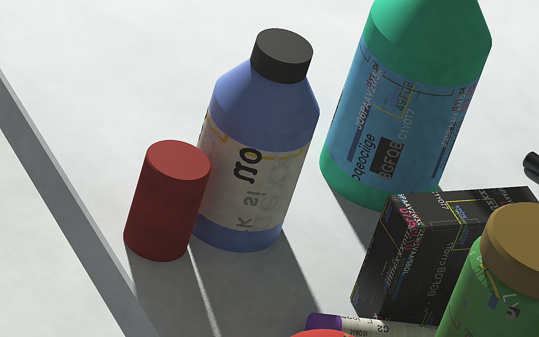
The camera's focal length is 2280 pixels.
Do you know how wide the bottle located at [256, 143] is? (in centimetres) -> Roughly 5.5 cm.
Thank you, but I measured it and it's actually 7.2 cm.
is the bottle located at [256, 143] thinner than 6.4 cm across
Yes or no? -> No.
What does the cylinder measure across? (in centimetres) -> Roughly 4.4 cm.
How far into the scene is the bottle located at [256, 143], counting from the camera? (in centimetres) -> Roughly 150.1 cm.
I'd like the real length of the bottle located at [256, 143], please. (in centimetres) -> Roughly 16 cm.
